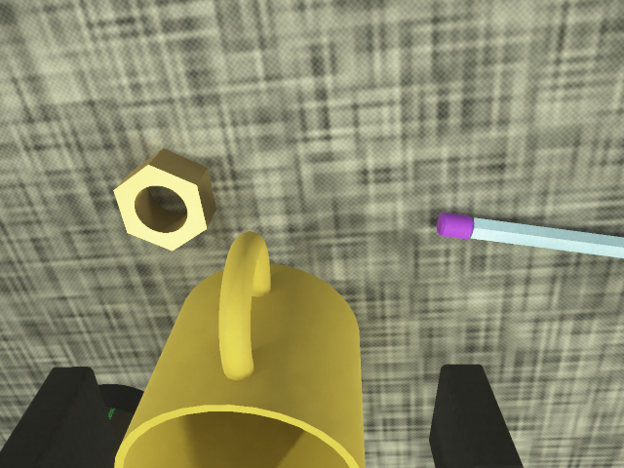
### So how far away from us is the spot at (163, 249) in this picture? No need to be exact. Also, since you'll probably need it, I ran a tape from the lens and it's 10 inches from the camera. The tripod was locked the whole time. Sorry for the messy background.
10 inches

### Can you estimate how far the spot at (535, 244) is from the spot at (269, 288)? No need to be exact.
5 inches

